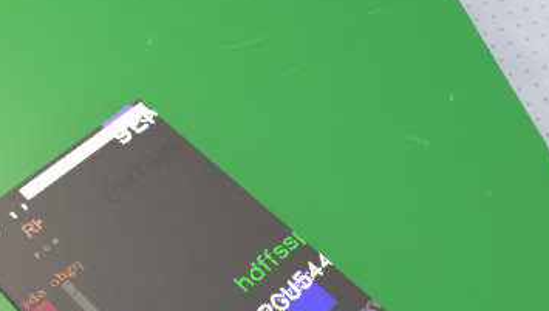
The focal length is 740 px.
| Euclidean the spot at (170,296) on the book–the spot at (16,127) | 15 centimeters |
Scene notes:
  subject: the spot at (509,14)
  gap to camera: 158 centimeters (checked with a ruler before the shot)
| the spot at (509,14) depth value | 158 centimeters |
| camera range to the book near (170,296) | 36 centimeters |
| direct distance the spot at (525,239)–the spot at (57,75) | 29 centimeters |
